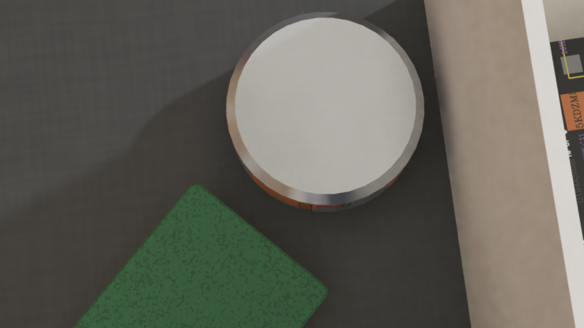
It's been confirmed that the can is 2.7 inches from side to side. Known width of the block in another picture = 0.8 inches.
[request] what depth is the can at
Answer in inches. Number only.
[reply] 13.5
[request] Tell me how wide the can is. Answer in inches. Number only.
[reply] 2.7
